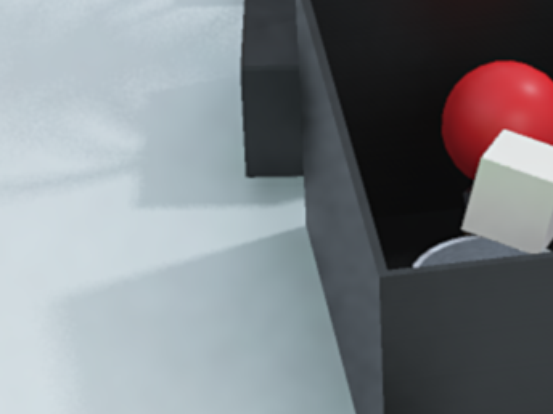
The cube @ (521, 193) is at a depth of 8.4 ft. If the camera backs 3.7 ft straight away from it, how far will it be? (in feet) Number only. 12.1
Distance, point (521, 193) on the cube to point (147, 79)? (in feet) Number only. 1.4
